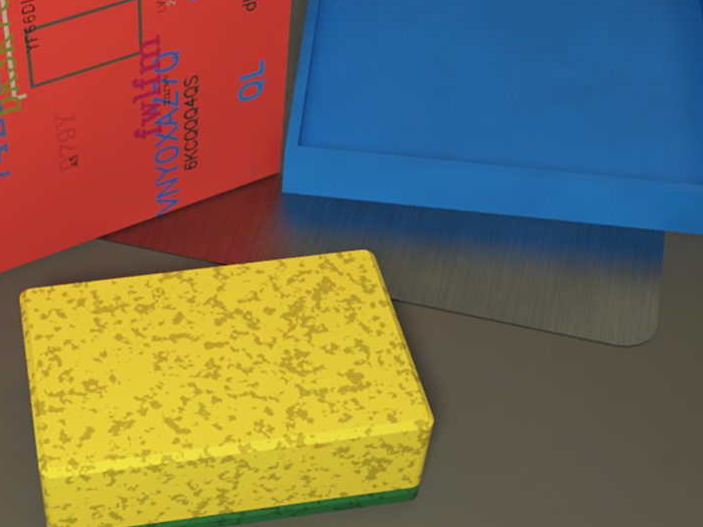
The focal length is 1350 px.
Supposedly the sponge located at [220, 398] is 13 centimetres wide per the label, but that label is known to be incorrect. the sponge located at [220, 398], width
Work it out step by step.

Distance ≈ 38.0 cm
Opposite edges: (34, 420), (415, 369)
Apparent size = √((415 - 34)² + (420 - 369)²) = 384 px
Real size = distance · apparent size / focal length = 38.0 · 384 / 1350 = 10.8 cm
